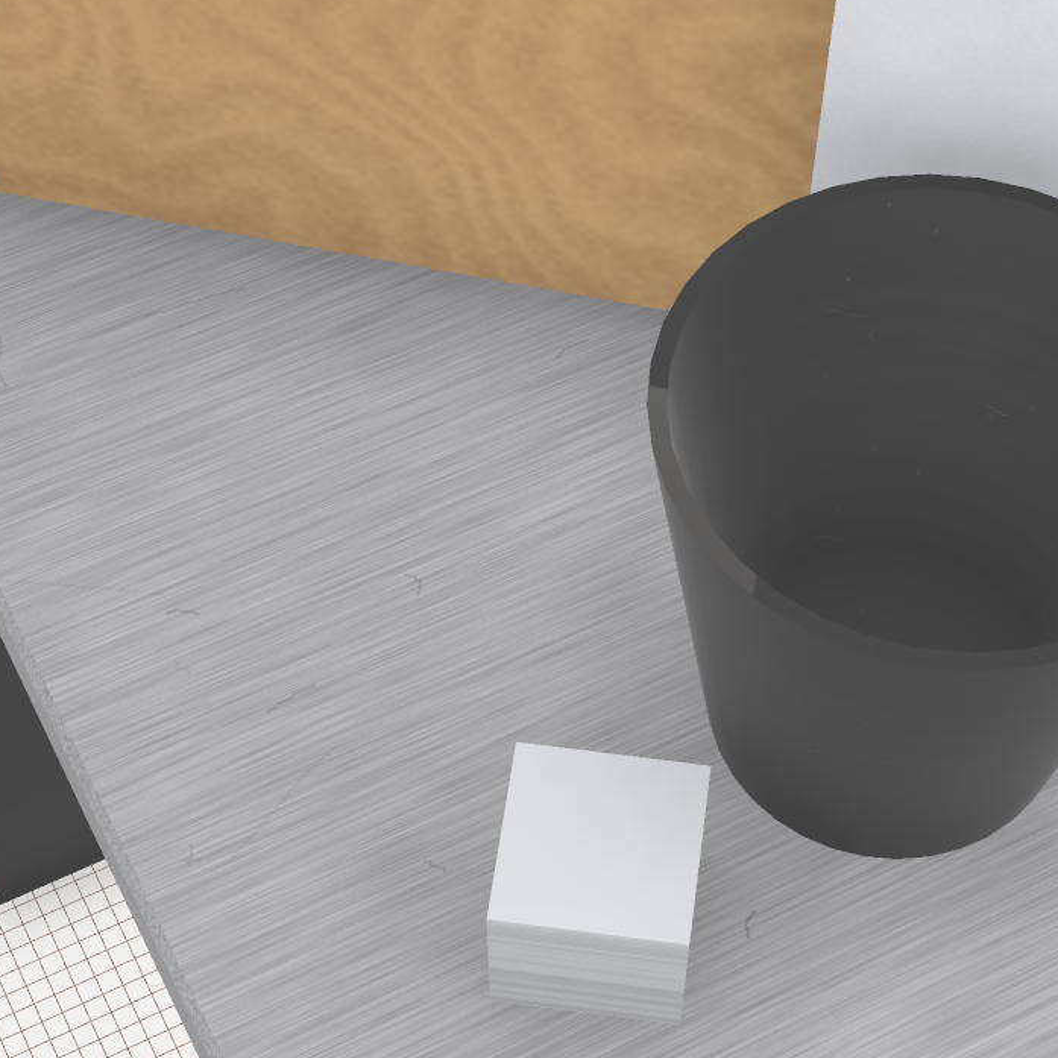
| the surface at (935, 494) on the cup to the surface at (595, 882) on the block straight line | 103 mm |
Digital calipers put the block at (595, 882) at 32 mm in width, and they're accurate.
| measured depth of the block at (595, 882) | 419 mm |
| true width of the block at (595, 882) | 32 mm |
